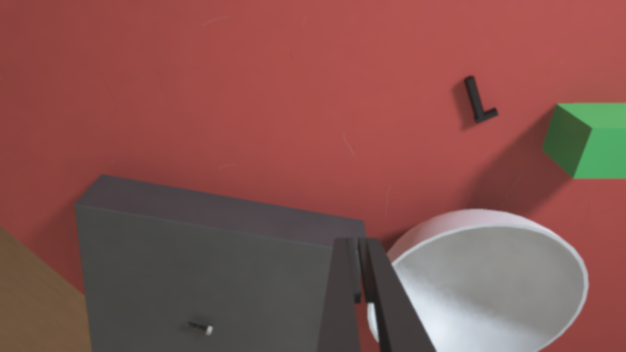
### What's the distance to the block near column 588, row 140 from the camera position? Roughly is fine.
Roughly 0.27 m

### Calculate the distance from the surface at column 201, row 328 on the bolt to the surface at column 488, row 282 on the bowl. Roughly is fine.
Roughly 0.28 m

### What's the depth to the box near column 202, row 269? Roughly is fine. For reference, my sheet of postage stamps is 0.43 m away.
Roughly 0.33 m

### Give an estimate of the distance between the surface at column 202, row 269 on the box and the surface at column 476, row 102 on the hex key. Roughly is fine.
Roughly 0.25 m

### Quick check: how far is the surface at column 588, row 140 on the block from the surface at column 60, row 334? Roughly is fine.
Roughly 2.04 m

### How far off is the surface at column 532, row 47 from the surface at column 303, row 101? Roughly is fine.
Roughly 0.17 m

